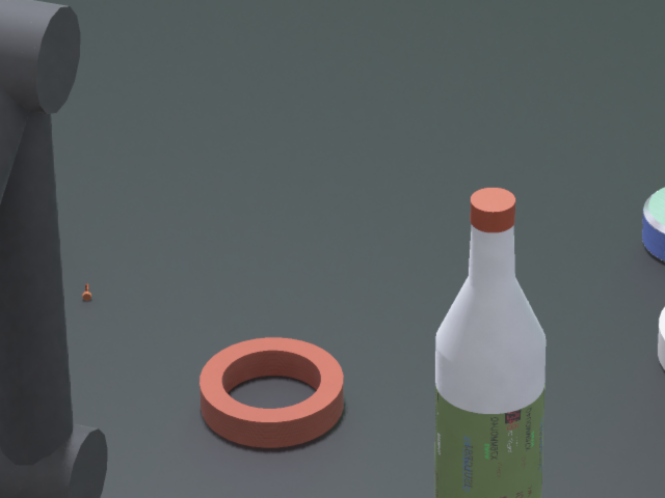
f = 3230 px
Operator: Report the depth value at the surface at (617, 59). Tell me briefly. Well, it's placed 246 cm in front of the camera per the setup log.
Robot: 246 cm from the camera.
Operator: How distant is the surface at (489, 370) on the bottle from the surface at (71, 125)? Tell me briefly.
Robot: 62 cm
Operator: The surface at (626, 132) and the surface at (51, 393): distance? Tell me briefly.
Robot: It comes to 68 cm.
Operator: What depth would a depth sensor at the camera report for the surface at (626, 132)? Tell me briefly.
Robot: The camera is 237 cm from the surface at (626, 132).
